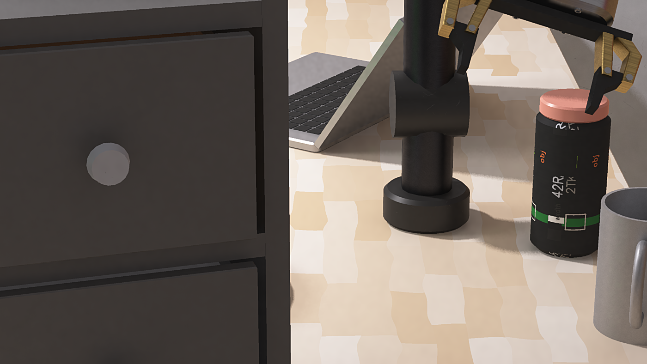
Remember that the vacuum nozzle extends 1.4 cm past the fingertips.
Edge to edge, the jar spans 7 cm.
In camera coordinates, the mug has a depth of 131 cm.
